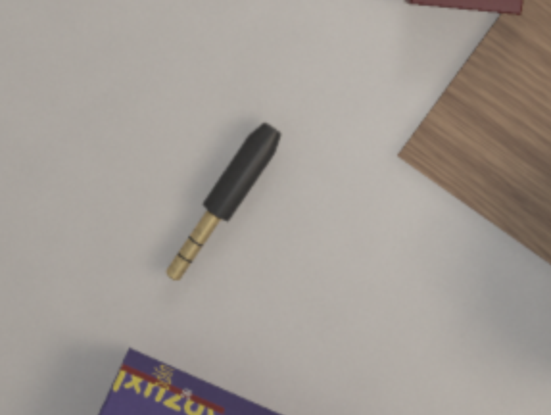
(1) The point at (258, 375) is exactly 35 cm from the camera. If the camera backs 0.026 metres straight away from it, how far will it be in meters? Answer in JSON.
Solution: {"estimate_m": 0.376}
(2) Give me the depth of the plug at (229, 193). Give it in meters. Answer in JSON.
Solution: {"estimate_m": 0.328}
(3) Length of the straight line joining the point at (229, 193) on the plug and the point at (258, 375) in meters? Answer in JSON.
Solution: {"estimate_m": 0.061}
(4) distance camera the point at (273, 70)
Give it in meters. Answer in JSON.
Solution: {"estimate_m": 0.33}
